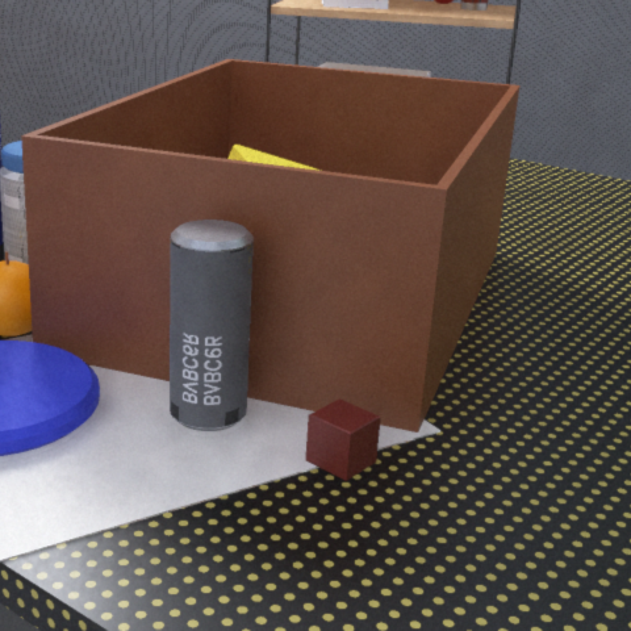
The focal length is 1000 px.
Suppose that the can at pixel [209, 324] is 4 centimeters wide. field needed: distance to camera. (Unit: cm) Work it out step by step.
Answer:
True size: about 4.0 cm (as stated)
Edges: (170, 325), (249, 325)
Size in pixels = 249 - 170 = 79 px
Distance = focal length * true size / size in pixels = 1000 * 4.0 / 79 = 50.6 cm
